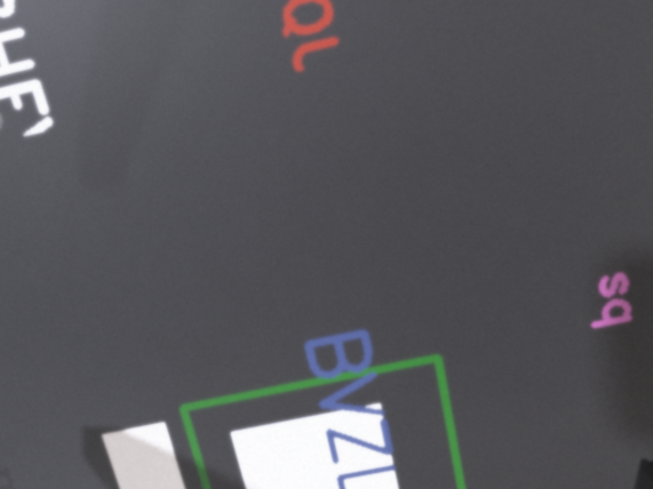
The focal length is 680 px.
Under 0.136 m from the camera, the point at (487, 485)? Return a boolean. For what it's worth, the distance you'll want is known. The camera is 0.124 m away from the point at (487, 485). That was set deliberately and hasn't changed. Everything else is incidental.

true

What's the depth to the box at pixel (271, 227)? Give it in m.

0.108 m

